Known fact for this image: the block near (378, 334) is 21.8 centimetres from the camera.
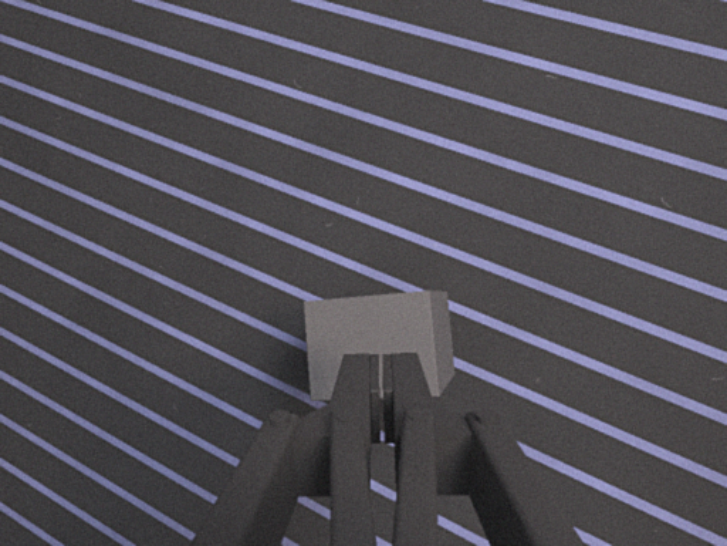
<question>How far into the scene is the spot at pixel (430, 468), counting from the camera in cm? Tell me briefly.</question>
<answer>Depth: 10.2 centimetres.</answer>
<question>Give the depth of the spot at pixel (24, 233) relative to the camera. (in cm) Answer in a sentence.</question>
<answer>The camera is 35.1 centimetres from the spot at pixel (24, 233).</answer>
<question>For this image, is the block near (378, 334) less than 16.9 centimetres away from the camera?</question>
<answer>No.</answer>
